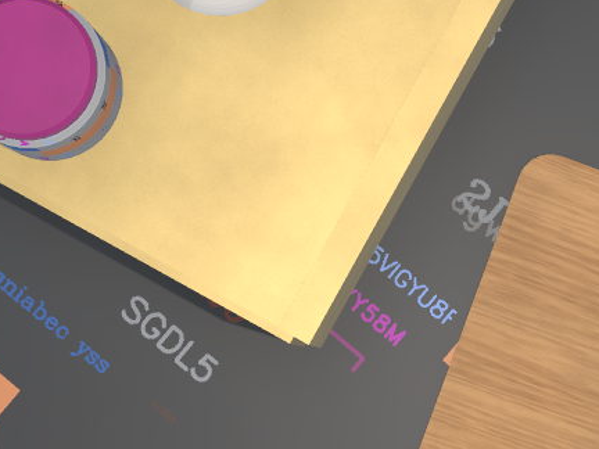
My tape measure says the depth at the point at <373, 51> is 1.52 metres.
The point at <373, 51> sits 1.52 metres from the camera.
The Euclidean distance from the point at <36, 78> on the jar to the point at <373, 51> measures 0.18 metres.
